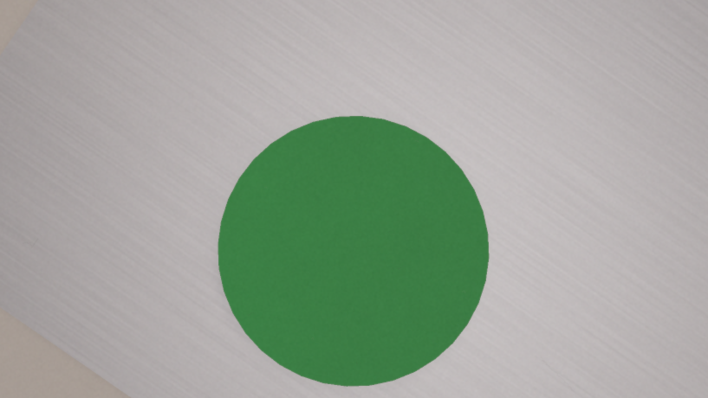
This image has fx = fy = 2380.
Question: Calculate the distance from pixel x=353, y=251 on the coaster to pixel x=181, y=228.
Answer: Roughly 5.8 centimetres

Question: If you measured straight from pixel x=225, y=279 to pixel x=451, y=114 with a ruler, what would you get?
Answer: Roughly 9.3 centimetres

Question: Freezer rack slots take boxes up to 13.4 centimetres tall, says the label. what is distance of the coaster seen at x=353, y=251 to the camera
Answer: Roughly 79 centimetres

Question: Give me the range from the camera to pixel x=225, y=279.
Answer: Roughly 79 centimetres

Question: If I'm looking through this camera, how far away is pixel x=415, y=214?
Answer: Roughly 79 centimetres

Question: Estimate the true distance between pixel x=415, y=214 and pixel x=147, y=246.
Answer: Roughly 9 centimetres

